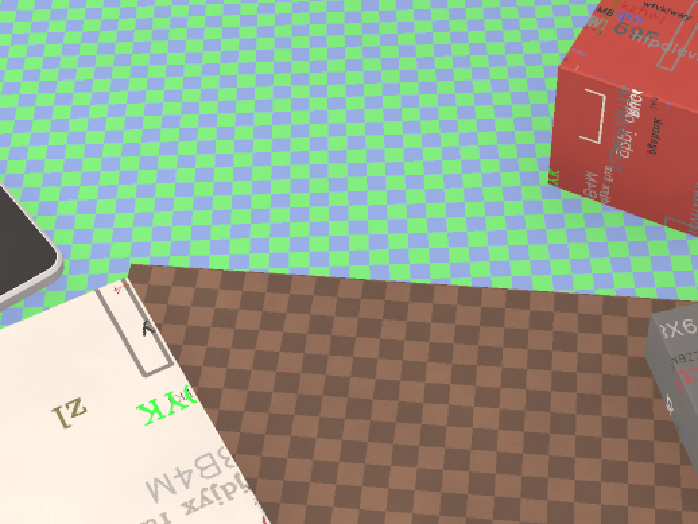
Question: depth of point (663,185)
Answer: 65.8cm

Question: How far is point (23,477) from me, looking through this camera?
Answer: 58.9cm

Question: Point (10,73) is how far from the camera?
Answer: 74.6cm

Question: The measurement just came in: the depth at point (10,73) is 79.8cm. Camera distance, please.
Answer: 79.8cm

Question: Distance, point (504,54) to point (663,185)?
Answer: 13cm

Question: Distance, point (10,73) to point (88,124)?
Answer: 5.5cm

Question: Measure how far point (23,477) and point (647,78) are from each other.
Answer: 29.7cm

